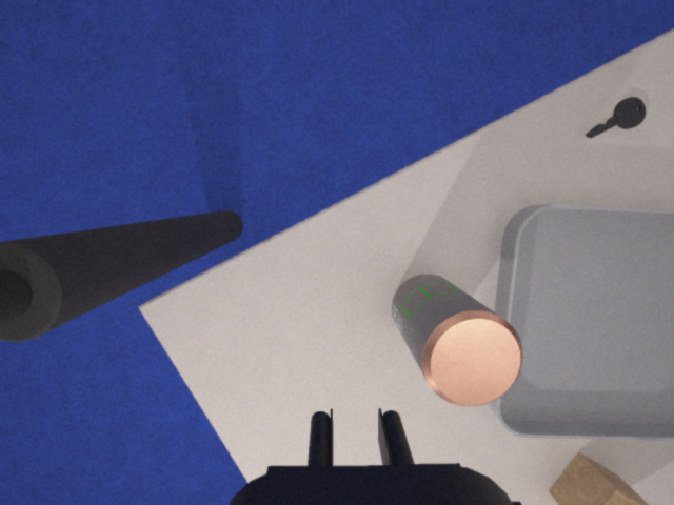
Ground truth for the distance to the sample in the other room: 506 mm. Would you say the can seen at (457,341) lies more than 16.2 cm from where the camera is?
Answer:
Yes.
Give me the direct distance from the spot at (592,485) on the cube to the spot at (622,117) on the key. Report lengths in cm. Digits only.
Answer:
34.5
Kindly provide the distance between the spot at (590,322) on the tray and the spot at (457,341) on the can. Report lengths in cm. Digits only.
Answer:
21.4
